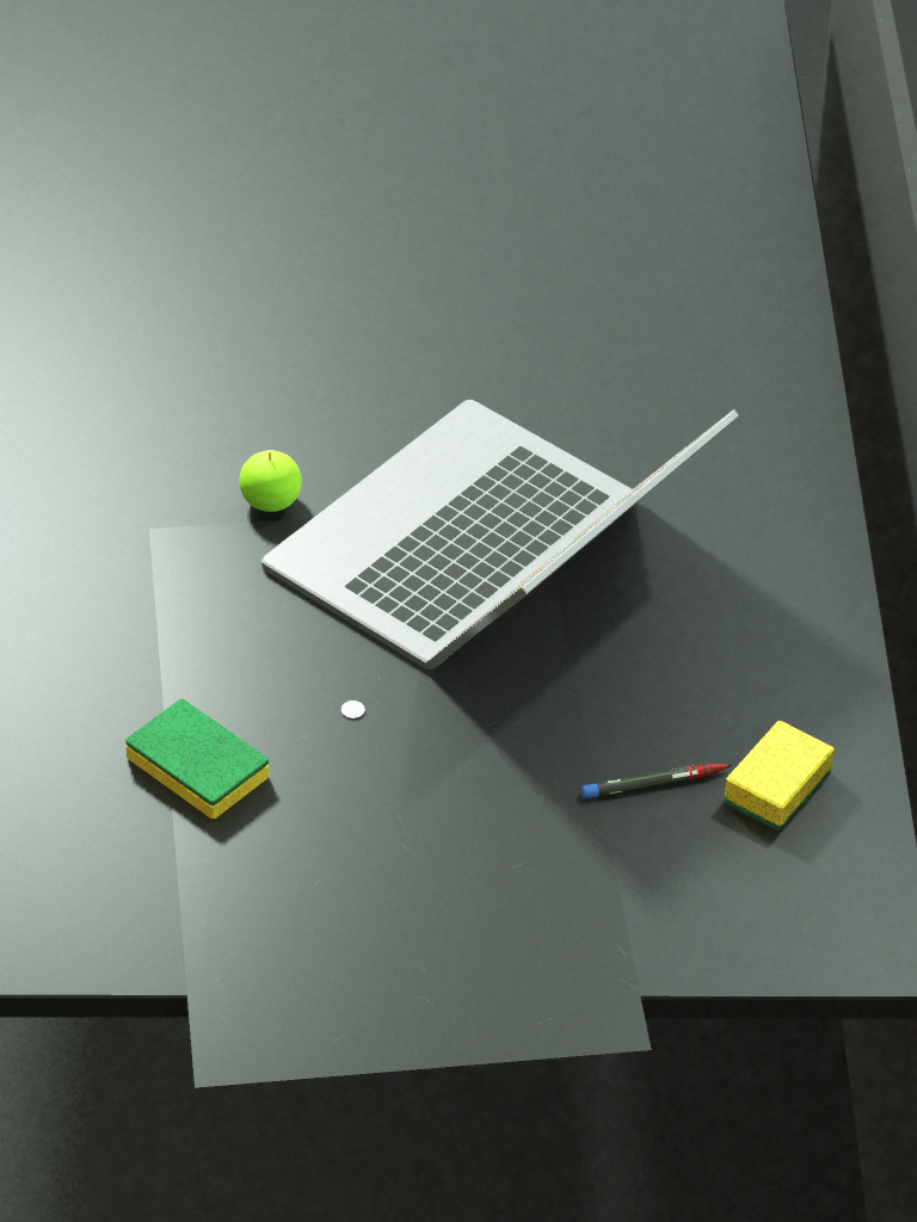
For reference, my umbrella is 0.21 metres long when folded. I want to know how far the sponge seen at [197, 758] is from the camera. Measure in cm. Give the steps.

Actual size ≈ 11.3 cm
Edges: (148, 723), (247, 793)
Size in the image = √((247 - 148)² + (793 - 723)²) = 121 px
Focal length ≈ 3270 px
Distance = focal length × actual size / size in the image = 3270 × 11.3 / 121 = 305.4 cm
